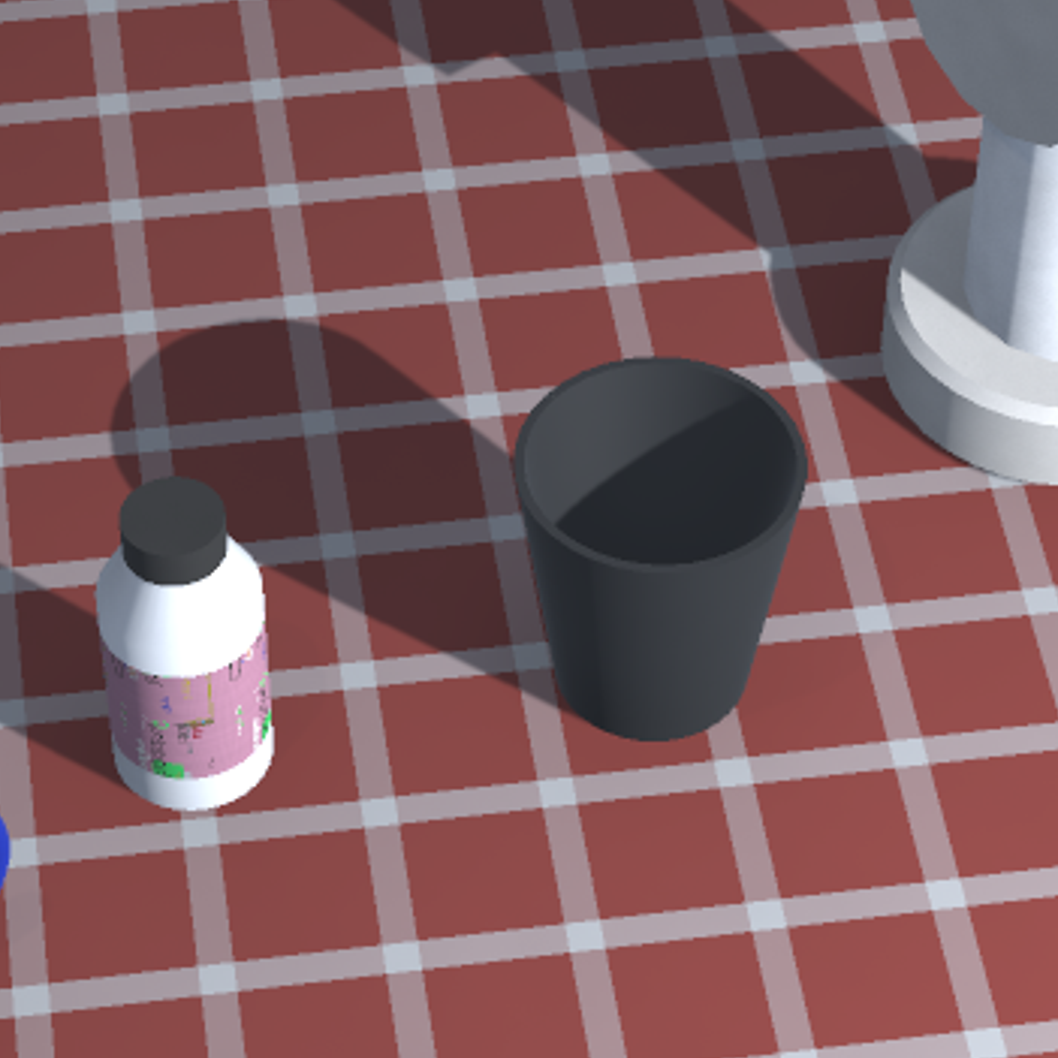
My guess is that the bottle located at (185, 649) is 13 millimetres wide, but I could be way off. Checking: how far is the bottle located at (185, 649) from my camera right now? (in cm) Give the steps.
Actual size ≈ 4.5 cm
Opposite edges: (103, 649), (262, 637)
Apparent size = sqrt((262 - 103)^2 + (649 - 637)^2) = 159 px
Focal length ≈ 4030 px
Distance = focal length * actual size / apparent size = 4030 * 4.5 / 159 = 114.1 cm
